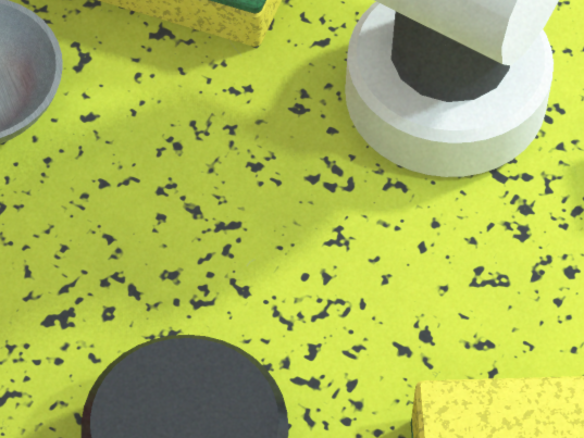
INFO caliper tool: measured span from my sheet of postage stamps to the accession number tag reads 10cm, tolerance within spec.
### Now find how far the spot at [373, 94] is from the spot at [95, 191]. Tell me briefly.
That's roughly 13.4cm.

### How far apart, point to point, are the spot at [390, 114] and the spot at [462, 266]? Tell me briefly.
I'd say 7.5cm.

